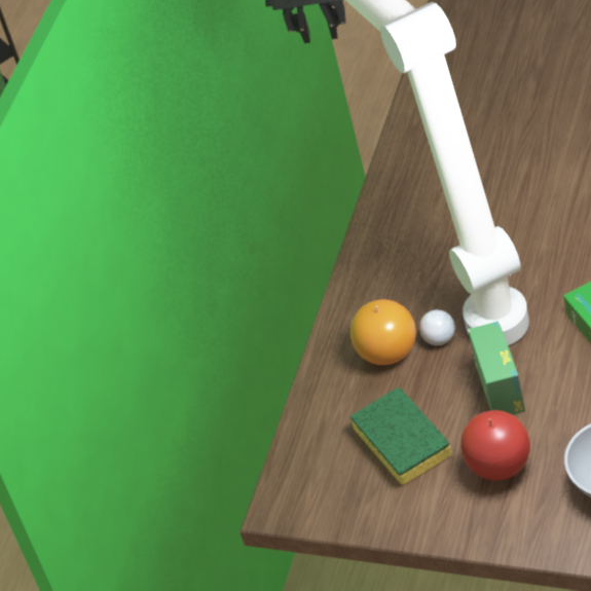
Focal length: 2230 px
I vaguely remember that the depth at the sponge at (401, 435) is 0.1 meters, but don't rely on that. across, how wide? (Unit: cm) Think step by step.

Depth ≈ 260.1 cm
Opposite edges: (377, 455), (424, 415)
Size in the image = √((424 − 377)² + (455 − 415)²) = 62 px
Real size = depth × size in the image ÷ focal length = 260.1 × 62 ÷ 2230 = 7.2 cm
